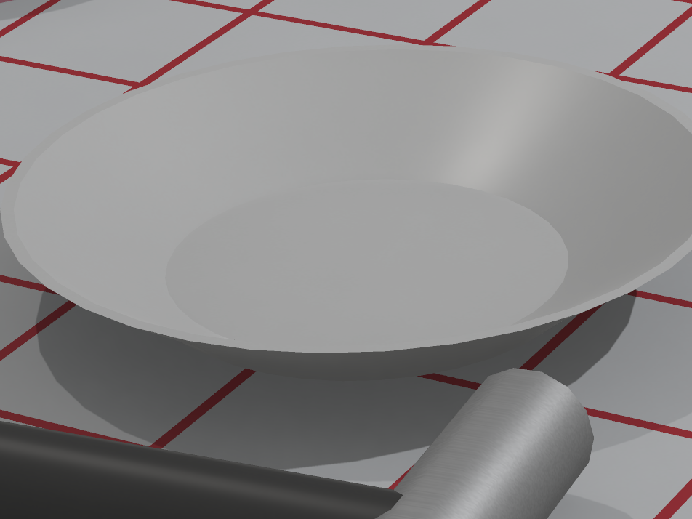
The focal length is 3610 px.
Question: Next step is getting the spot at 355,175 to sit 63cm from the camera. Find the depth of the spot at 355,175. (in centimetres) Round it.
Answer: ~85cm

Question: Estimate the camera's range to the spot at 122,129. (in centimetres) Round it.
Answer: ~85cm

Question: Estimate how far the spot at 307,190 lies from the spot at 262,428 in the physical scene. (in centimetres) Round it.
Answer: ~11cm

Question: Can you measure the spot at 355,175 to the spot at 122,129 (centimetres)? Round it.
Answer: ~6cm

